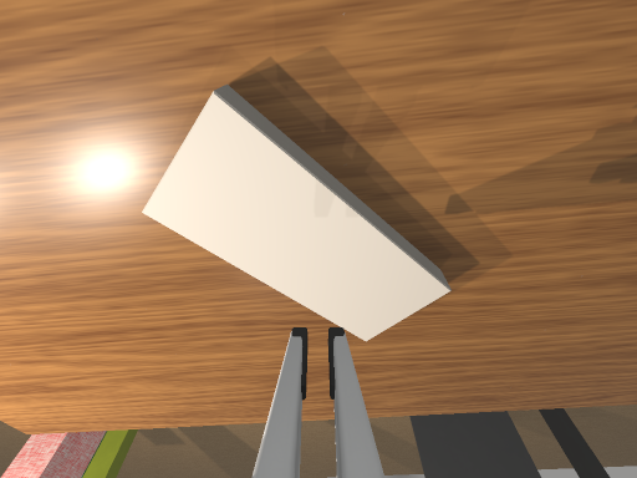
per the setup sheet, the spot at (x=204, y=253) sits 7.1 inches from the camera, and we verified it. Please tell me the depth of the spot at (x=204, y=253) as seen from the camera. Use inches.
7.1
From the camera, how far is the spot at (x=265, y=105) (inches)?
5
